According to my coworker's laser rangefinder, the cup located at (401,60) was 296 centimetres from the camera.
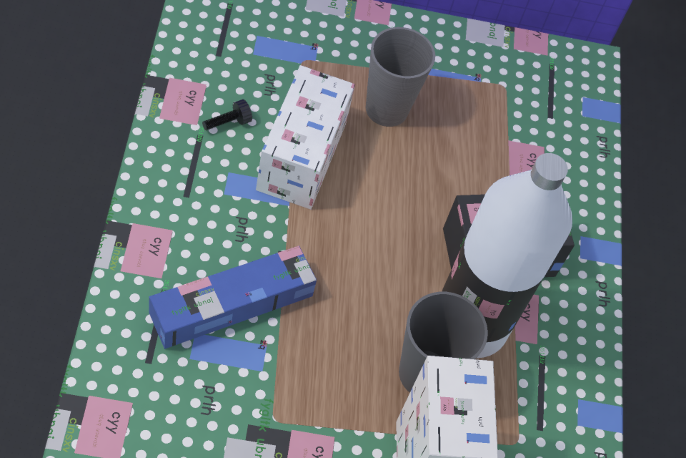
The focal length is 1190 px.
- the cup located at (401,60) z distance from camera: 296 centimetres.
